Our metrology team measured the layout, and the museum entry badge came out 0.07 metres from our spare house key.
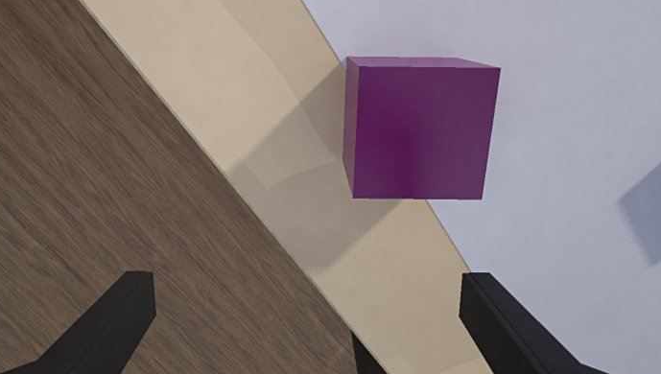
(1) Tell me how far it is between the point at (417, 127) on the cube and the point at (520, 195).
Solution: About 0.084 metres
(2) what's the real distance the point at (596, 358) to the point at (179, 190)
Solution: About 0.773 metres
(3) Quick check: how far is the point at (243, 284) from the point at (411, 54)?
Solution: About 0.845 metres
